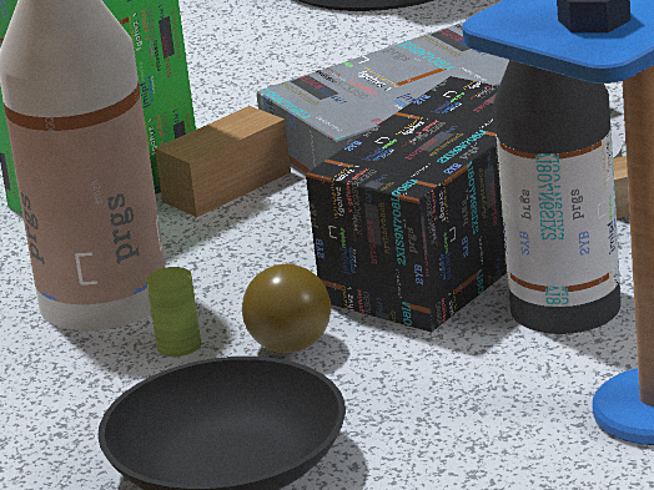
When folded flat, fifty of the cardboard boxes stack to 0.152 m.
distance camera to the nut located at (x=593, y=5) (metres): 1.022
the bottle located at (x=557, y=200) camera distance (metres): 1.194
